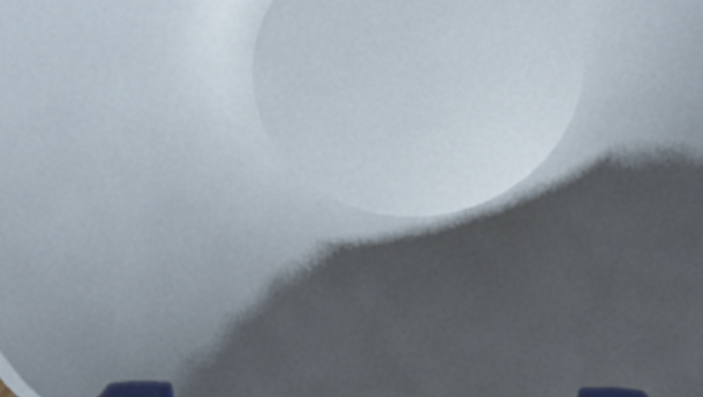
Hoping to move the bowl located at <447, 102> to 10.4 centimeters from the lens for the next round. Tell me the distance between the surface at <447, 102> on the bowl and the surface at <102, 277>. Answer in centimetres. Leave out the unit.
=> 7
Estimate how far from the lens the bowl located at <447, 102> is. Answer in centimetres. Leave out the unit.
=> 16.2
